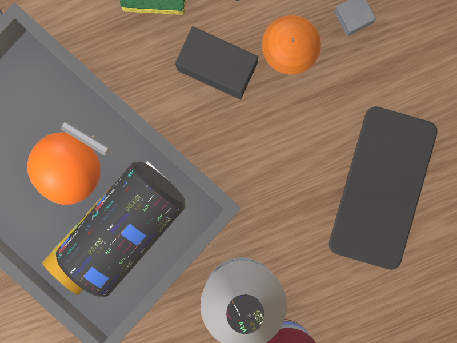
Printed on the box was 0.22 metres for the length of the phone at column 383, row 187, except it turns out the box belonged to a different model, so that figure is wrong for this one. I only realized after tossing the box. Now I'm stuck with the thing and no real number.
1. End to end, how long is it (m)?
0.16 metres
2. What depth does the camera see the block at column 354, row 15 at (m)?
1.24 metres
